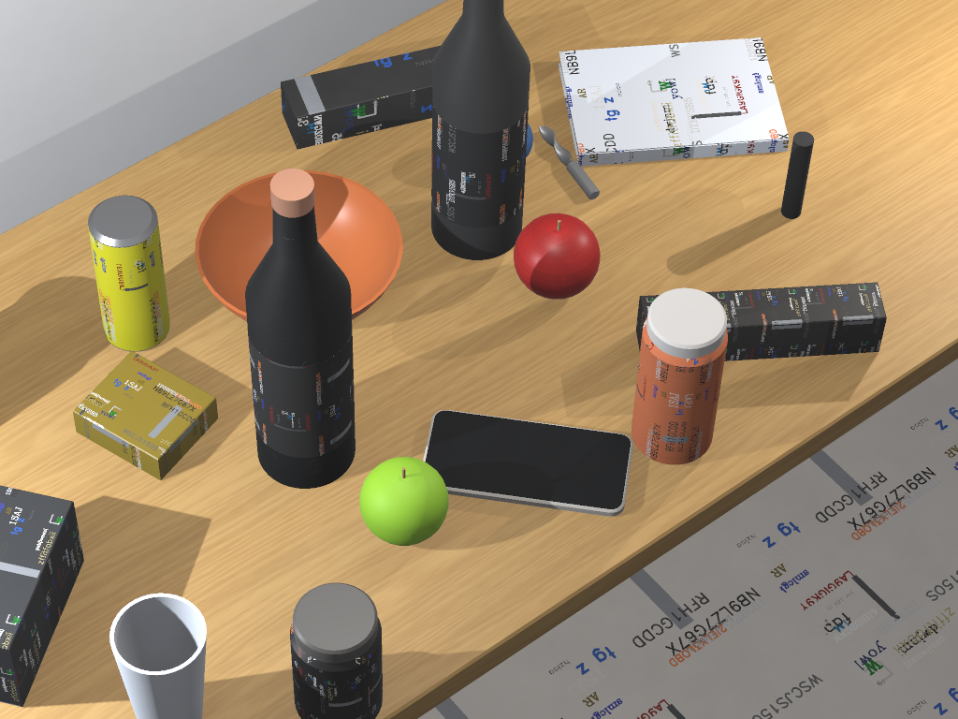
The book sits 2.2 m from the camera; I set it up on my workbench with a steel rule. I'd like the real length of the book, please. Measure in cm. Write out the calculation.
Distance = 220.0 cm (as stated)
Edges: (567, 109), (776, 93)
Size in the image = sqrt((776 - 567)^2 + (109 - 93)^2) = 210 px
Focal length ≈ 2500 px
Actual size = distance * size in the image / focal length = 220.0 * 210 / 2500 = 18.5 cm
